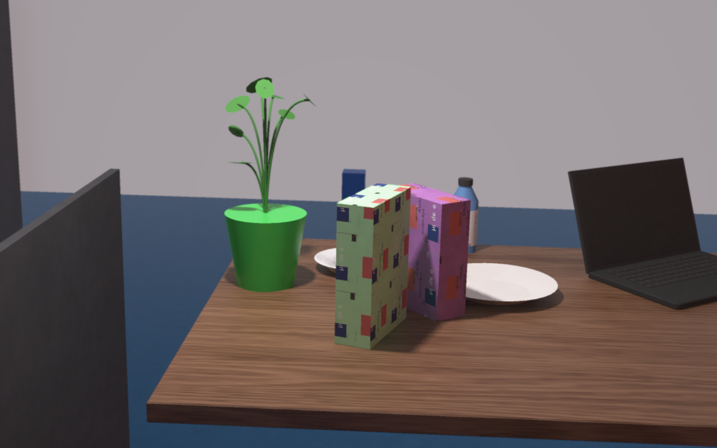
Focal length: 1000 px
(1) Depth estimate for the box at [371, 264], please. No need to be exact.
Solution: 149 cm
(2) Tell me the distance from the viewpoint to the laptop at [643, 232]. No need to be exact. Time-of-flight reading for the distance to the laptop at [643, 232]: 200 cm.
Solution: 200 cm
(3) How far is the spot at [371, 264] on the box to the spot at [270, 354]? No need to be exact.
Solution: 20 cm
